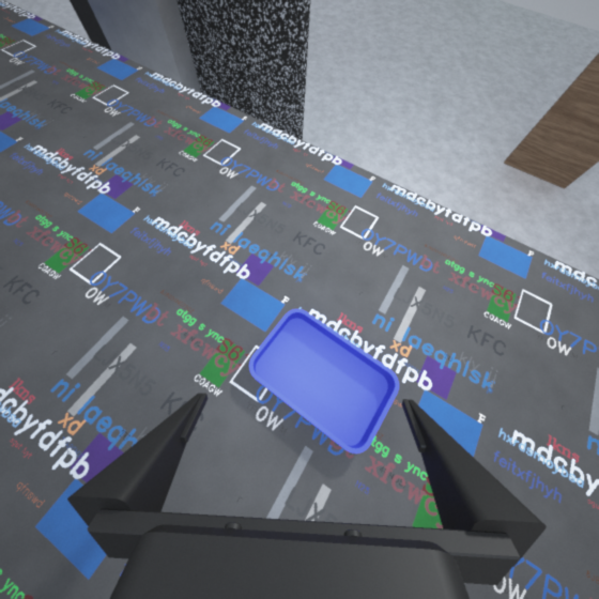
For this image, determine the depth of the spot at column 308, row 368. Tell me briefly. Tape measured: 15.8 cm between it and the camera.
That's 15.8 cm.
